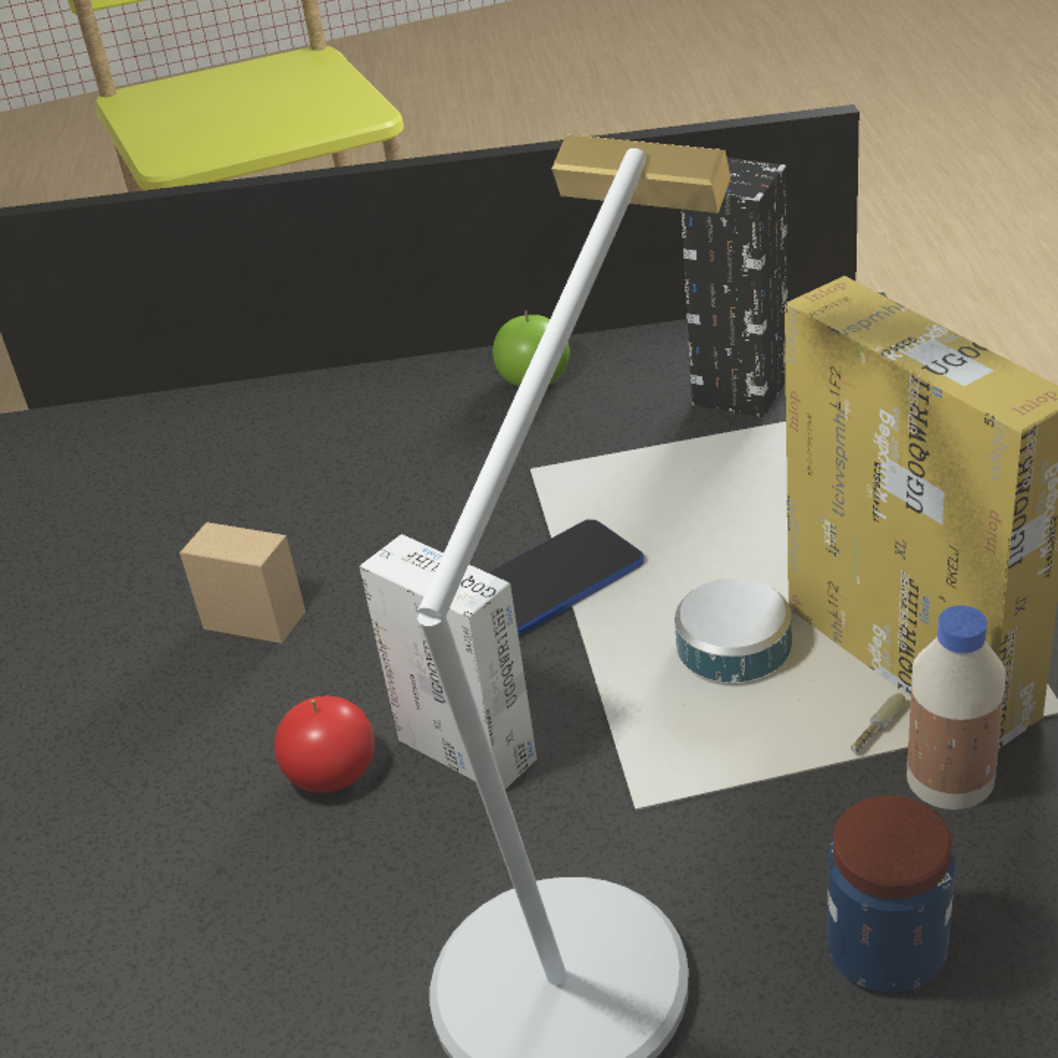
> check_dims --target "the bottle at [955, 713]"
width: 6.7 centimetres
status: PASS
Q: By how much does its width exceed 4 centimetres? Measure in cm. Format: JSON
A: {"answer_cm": 2.7}
